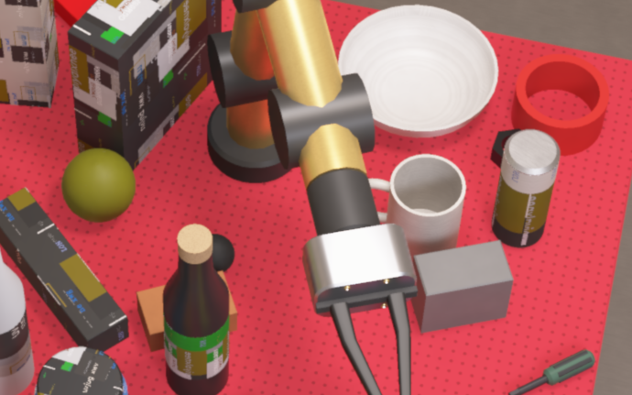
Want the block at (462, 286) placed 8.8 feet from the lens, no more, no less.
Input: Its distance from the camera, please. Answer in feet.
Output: approximately 6.7 feet
